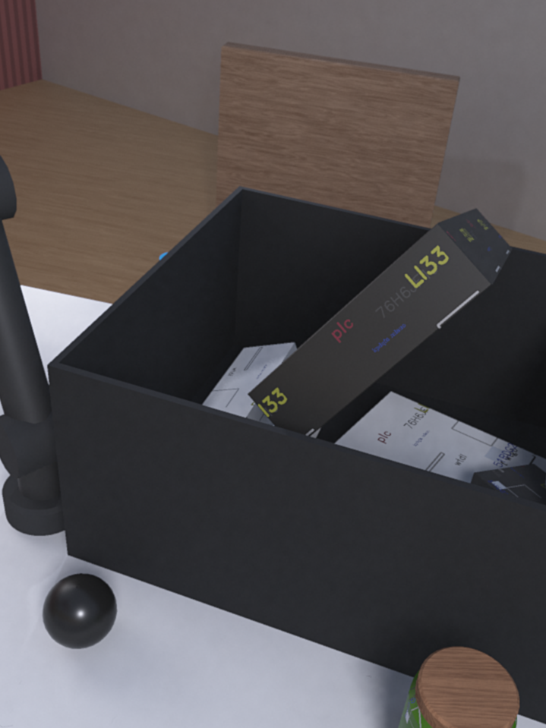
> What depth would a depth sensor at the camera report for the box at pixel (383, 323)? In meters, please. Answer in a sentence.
The depth of the box at pixel (383, 323) is 0.605 m.
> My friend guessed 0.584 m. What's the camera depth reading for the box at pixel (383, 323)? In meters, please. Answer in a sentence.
The z-distance from the camera to the box at pixel (383, 323) is 0.605 m.
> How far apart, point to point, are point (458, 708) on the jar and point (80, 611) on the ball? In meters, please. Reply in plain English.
Straight-line distance, point (458, 708) on the jar to point (80, 611) on the ball: 0.304 m.
